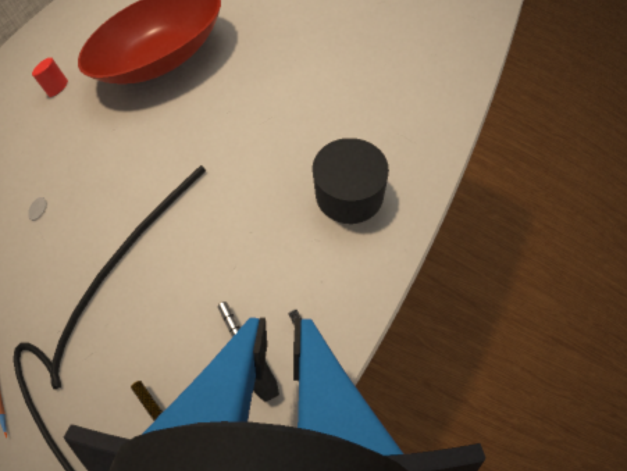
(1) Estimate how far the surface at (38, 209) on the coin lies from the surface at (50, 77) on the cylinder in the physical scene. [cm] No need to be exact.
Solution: 16 centimeters
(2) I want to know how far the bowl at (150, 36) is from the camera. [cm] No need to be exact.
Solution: 31 centimeters
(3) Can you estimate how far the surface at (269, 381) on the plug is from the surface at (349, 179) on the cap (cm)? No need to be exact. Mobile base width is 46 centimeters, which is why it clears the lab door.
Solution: 11 centimeters
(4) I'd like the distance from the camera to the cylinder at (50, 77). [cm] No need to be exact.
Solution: 28 centimeters
